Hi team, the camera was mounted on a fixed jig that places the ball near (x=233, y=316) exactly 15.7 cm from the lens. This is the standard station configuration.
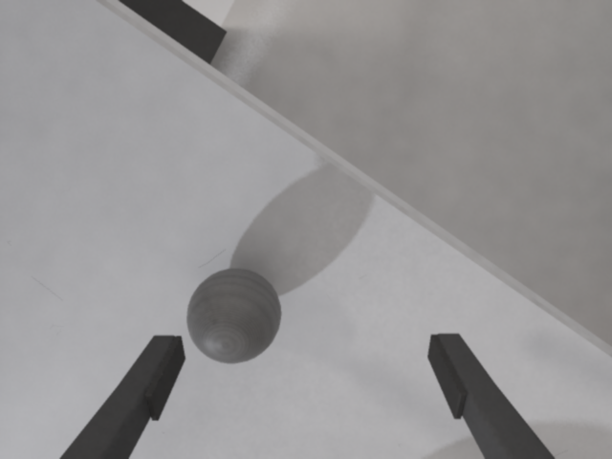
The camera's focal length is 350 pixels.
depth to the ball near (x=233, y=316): 15.7 cm
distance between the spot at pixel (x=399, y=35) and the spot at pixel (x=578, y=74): 55.2 cm
